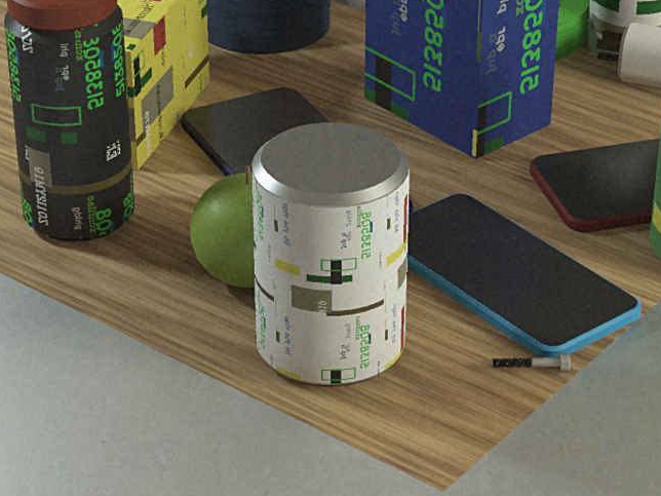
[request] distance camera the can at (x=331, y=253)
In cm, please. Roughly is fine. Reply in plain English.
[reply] It's about 91 cm away.
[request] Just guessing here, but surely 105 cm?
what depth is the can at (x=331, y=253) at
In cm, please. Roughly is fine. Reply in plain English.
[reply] I'd estimate 91 cm.
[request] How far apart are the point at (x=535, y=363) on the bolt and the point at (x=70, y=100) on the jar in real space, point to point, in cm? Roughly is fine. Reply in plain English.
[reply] Somewhere around 27 cm.
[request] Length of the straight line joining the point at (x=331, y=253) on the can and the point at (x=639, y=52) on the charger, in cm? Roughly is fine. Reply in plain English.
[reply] Close to 36 cm.
